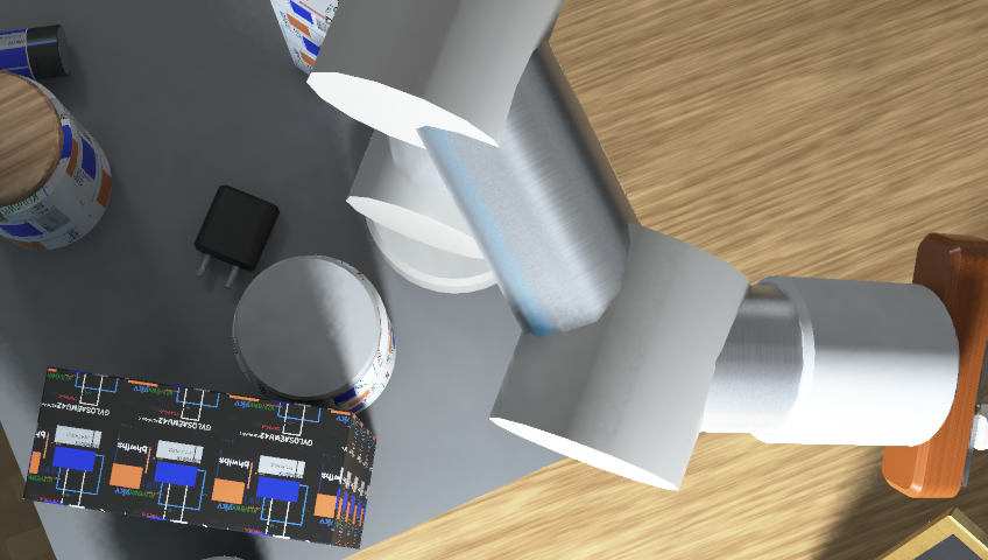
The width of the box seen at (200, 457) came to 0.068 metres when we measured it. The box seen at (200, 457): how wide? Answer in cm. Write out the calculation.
Actual size ≈ 6.8 cm (as stated)
Answer: 6.8 cm
